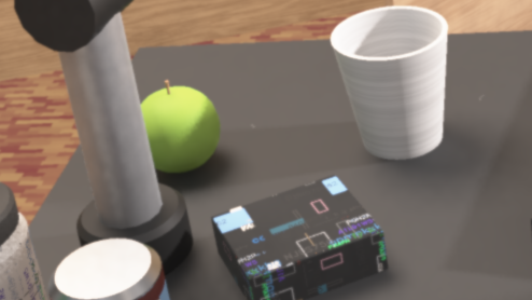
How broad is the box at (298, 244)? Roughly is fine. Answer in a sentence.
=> It measures about 9 cm.
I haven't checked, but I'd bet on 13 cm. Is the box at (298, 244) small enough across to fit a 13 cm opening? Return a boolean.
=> true
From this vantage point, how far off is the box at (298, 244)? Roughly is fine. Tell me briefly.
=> Estimated at 78 cm.
